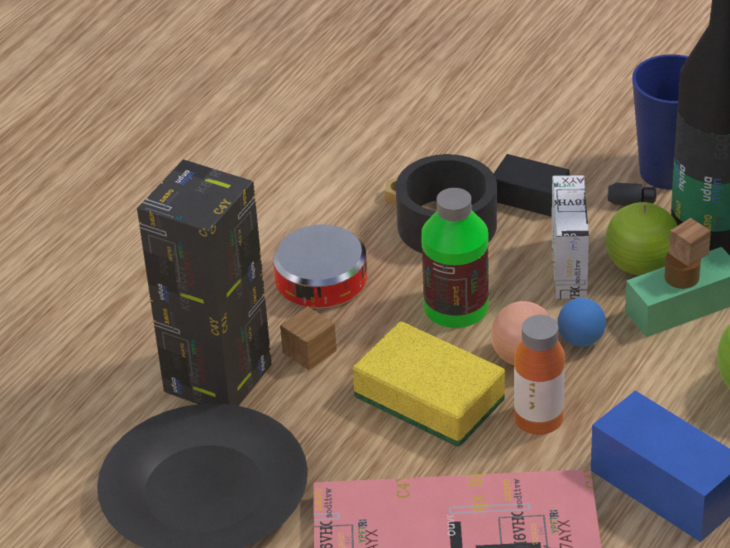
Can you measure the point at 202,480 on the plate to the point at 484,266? About 0.32 m
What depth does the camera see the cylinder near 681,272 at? About 1.88 m
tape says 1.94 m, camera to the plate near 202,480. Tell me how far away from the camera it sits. 1.94 m
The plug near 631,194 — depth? About 2.19 m
